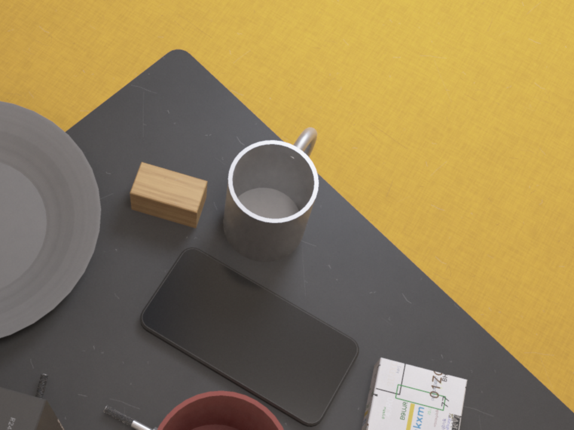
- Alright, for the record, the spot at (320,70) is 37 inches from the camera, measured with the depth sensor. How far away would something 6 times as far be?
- Going by the figure you gave, it's 222 inches.
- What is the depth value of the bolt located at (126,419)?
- The depth is 30.8 inches.
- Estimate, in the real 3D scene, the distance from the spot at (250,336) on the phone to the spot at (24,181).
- 9.7 inches
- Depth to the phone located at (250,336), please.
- 32.3 inches from the camera.
